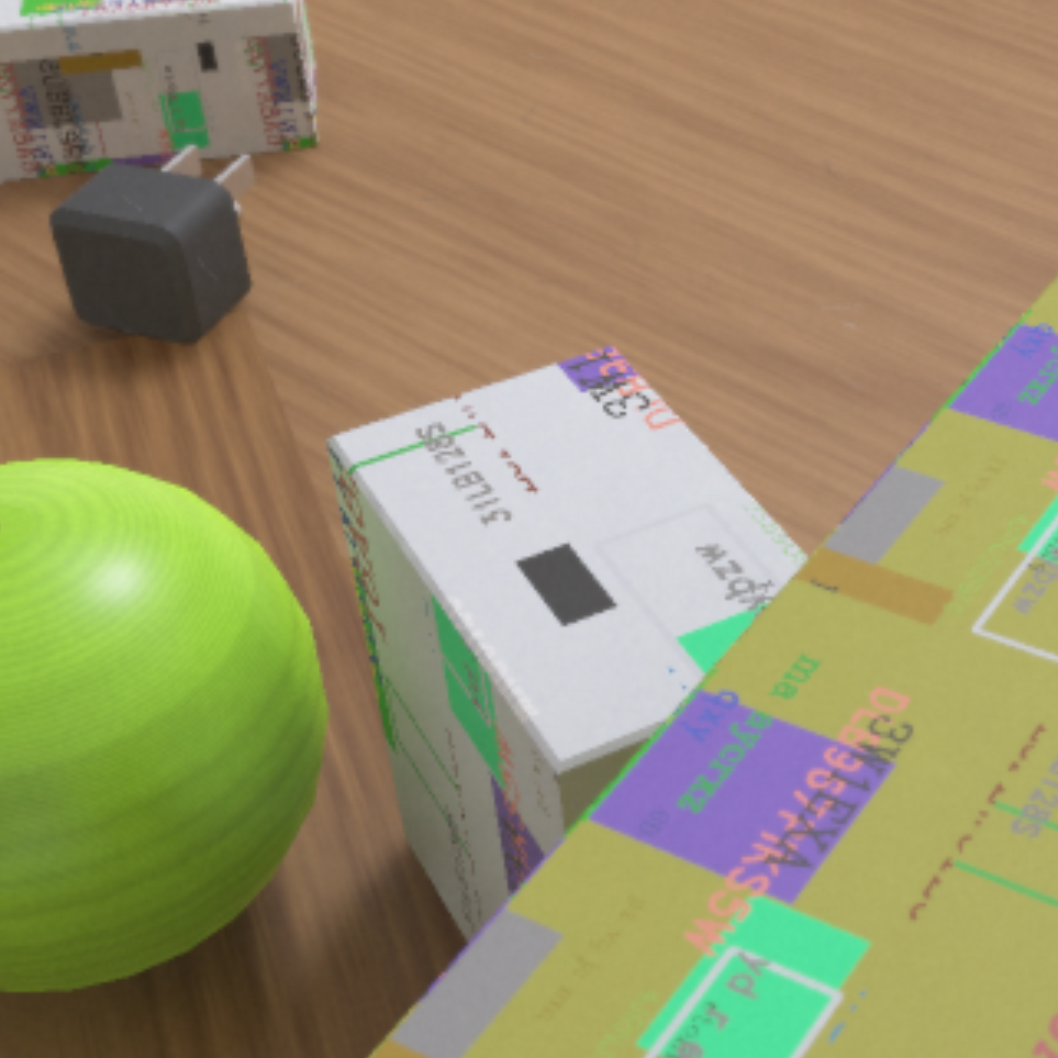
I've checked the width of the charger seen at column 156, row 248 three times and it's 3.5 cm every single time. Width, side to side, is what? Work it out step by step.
Physical span ≈ 3.5 cm, as given
No estimate is needed, so the answer is 3.5 cm.
